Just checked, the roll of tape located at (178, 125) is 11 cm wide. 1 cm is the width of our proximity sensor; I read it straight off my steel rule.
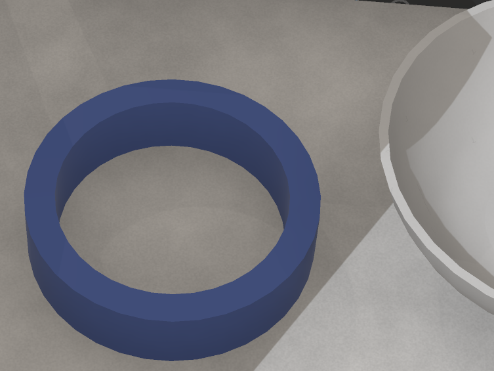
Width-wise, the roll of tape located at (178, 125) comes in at 11 cm.
